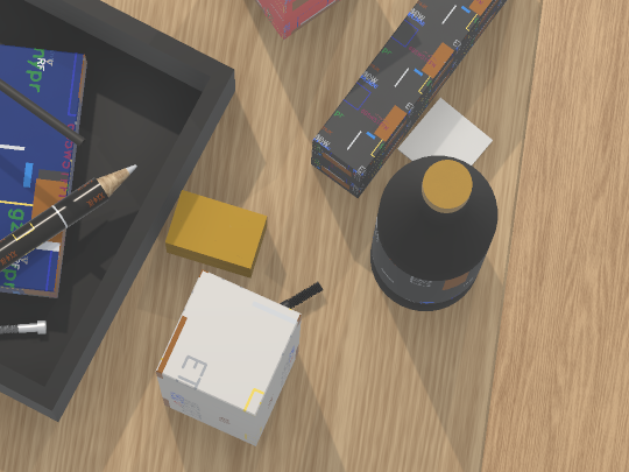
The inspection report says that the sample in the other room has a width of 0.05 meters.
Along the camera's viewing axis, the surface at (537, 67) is 3.35 meters out.
